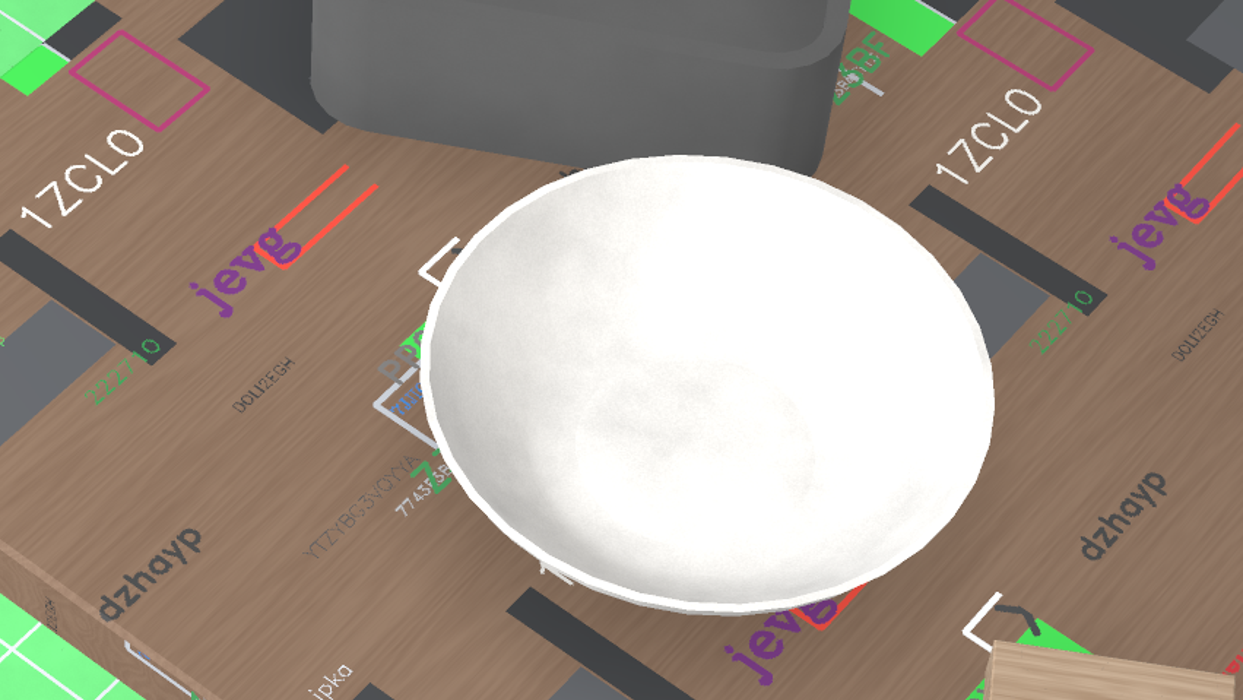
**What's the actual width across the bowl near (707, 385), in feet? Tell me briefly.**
roughly 0.6 feet

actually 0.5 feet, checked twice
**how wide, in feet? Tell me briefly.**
0.5 feet wide.

